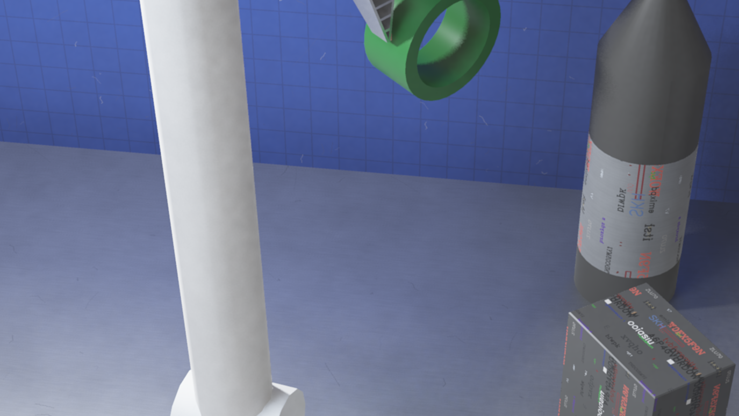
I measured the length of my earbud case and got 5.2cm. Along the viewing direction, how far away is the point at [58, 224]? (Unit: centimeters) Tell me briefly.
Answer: The point at [58, 224] has a depth from the camera of 135.3cm.
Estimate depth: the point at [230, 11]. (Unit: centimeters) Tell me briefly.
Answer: Seen from the camera, the point at [230, 11] lies at a depth of 68.6cm.
